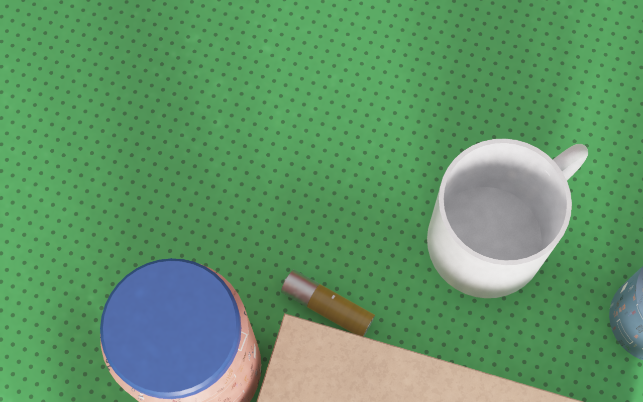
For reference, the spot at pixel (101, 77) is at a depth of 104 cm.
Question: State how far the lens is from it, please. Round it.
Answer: 104 cm.

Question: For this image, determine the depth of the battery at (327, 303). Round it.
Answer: 95 cm.

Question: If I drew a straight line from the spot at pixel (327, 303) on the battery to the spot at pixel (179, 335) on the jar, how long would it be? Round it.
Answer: 20 cm.

